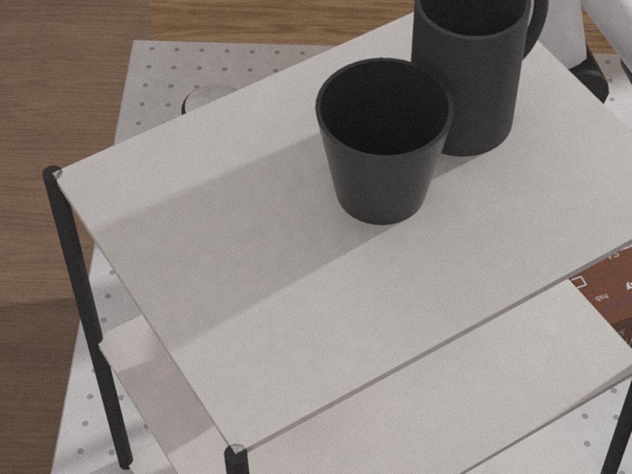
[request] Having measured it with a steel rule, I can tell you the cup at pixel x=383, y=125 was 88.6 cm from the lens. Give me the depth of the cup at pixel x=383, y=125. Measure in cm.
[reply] 88.6 cm
